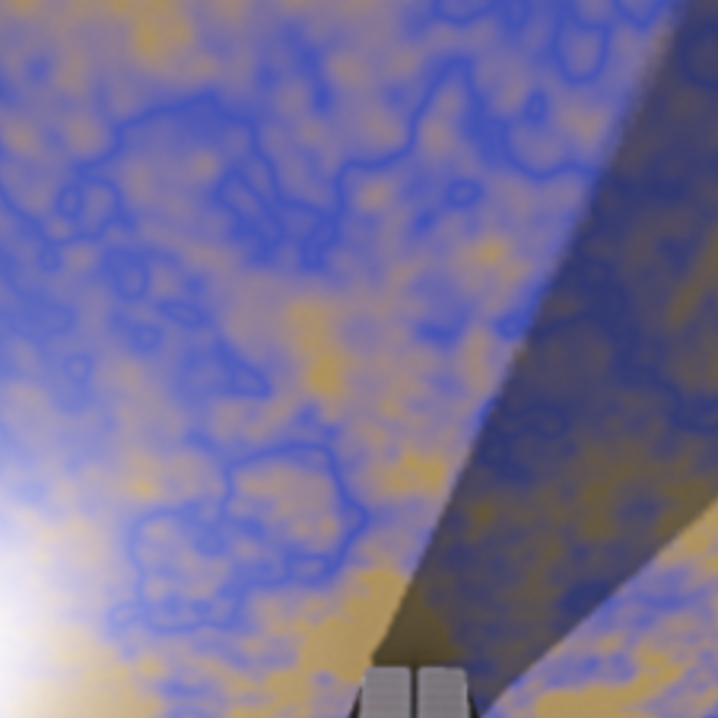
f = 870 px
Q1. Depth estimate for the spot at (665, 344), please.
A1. 103 millimetres

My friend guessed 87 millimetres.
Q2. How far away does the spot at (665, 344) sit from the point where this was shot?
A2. 103 millimetres

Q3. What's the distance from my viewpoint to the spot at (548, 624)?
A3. 119 millimetres

